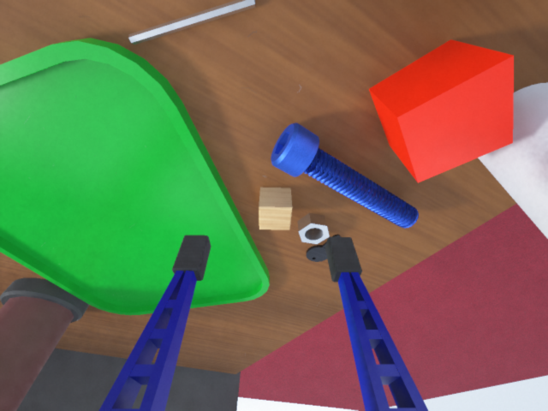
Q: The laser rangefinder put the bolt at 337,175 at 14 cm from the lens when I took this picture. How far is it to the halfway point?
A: 7 cm.
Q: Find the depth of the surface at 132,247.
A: 21.6 cm.
